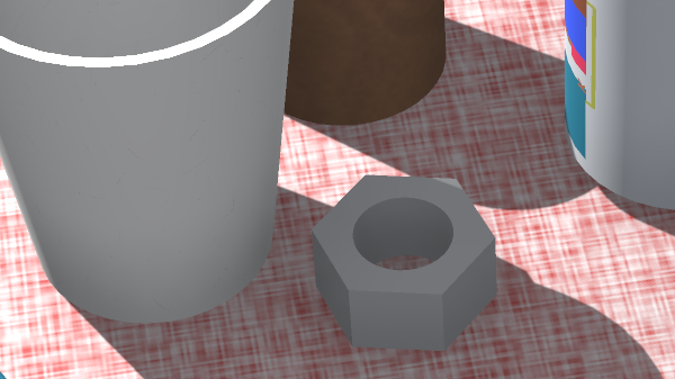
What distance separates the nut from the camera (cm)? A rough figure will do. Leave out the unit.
77

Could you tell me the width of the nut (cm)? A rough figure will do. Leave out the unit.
4

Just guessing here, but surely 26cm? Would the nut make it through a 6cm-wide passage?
Yep

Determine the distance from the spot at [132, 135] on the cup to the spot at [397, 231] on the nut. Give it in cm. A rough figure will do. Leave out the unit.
9

